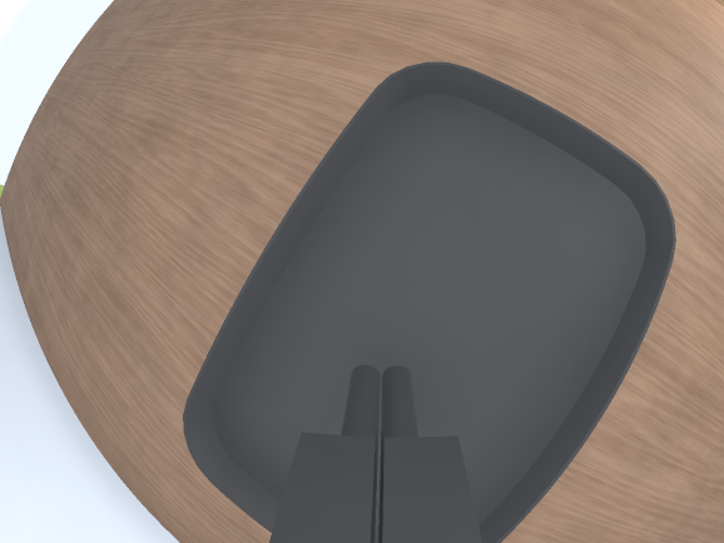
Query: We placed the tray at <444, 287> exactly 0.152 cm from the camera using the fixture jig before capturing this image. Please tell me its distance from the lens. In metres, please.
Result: 0.152 cm can't be right. It looks like about 0.152 meters.
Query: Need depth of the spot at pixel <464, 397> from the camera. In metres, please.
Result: 0.143 meters
